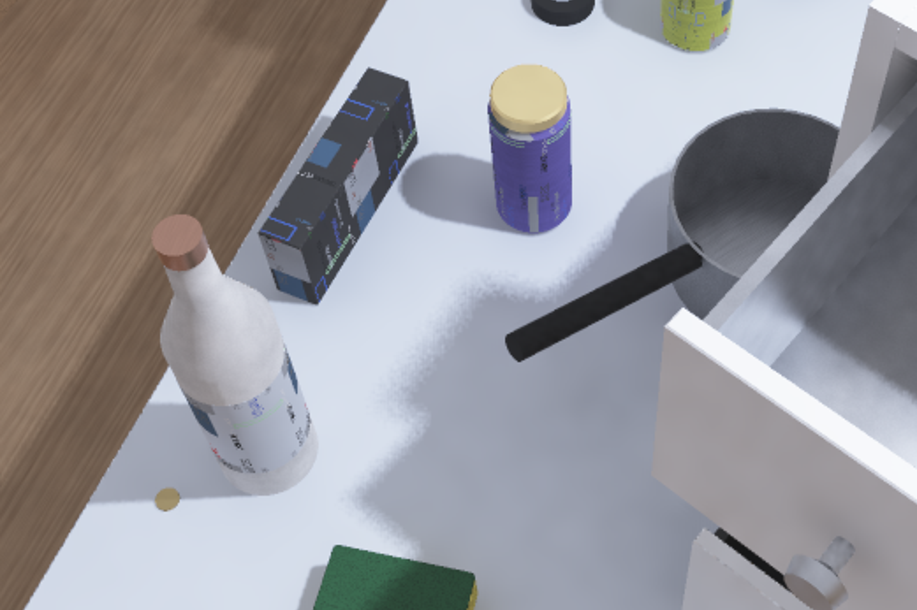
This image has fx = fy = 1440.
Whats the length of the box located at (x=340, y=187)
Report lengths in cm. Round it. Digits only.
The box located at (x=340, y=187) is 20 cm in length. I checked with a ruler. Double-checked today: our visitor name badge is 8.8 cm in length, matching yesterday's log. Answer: 20
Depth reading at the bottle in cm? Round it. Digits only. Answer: 93
